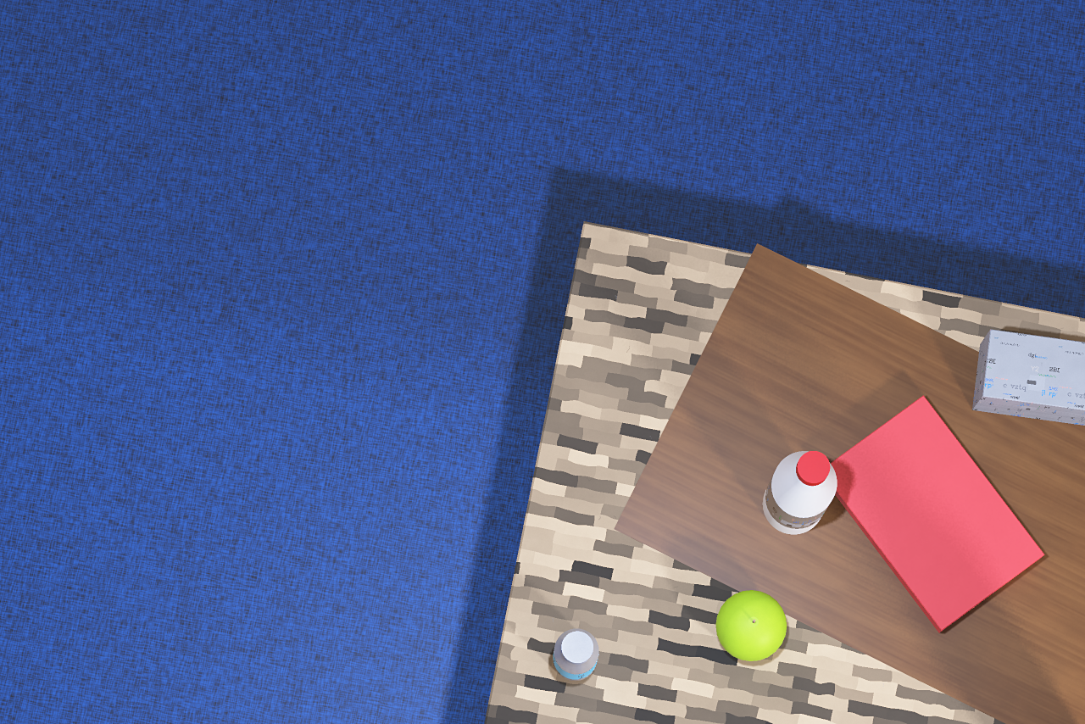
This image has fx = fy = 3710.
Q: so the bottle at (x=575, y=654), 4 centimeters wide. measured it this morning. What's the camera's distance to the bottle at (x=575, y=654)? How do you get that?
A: Actual size ≈ 4.0 cm, as given
Endpoints: (553, 650), (597, 659)
Size in the image = √((597 − 553)² + (659 − 650)²) = 45 px
Depth = focal length × actual size / size in the image = 3710 × 4.0 / 45 = 329.8 cm
